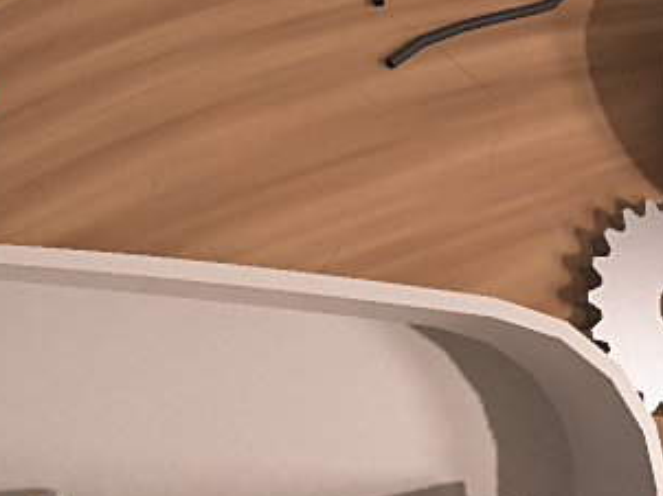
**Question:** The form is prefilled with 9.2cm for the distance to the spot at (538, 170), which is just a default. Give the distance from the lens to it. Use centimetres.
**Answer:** 12.9

